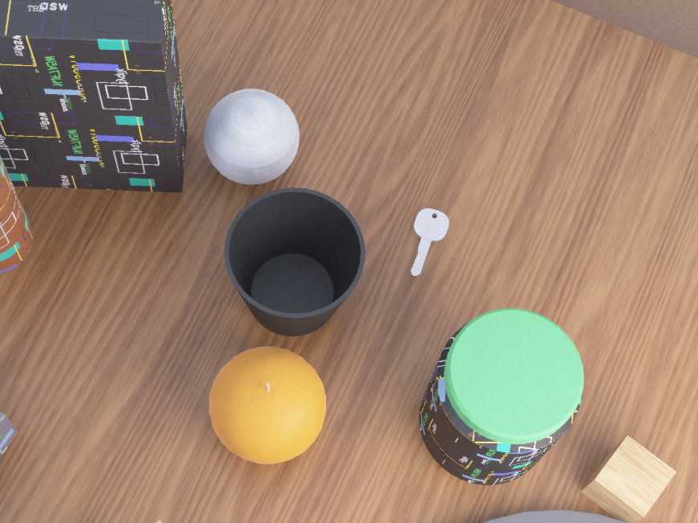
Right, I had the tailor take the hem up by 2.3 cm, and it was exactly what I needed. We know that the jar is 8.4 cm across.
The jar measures 8.4 cm across.
